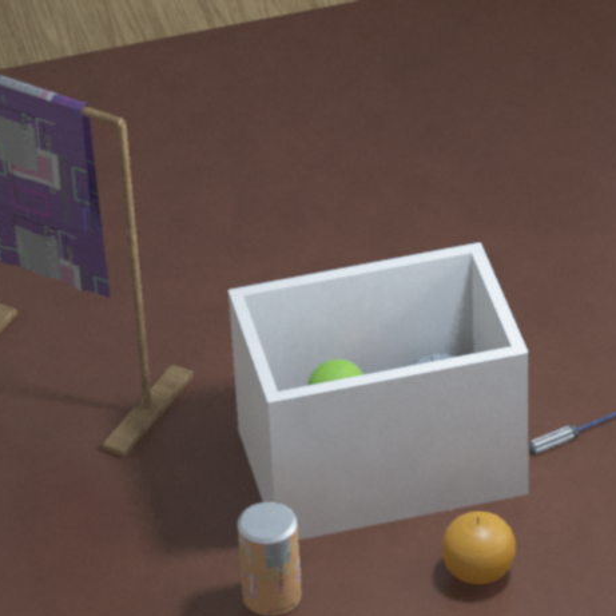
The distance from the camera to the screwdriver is 4.56 metres.
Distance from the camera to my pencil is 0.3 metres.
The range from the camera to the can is 4.31 metres.
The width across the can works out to 0.06 metres.
